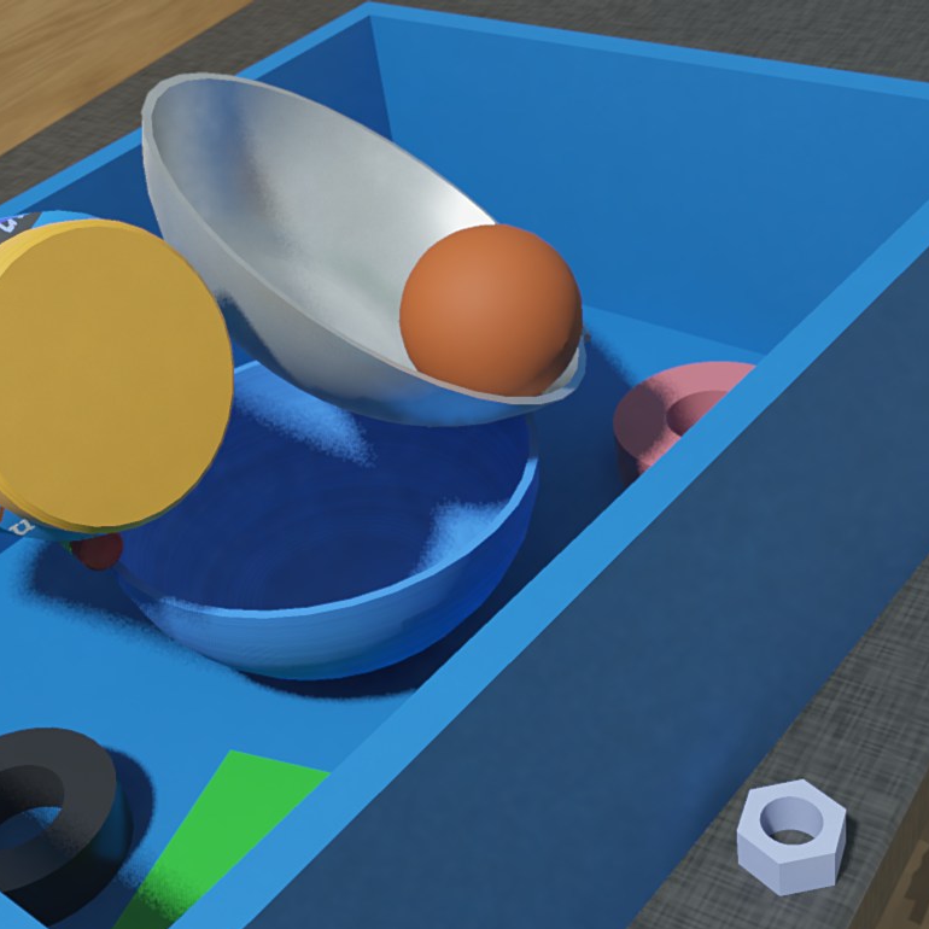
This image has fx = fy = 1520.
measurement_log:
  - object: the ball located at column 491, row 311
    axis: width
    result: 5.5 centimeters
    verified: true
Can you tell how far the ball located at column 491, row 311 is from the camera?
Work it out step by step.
Real size ≈ 5.5 cm (your figure)
Endpoints: (406, 282), (581, 335)
Apparent size = √((581 − 406)² + (335 − 282)²) = 183 px
Distance = focal length × real size / apparent size = 1520 × 5.5 / 183 = 45.7 cm
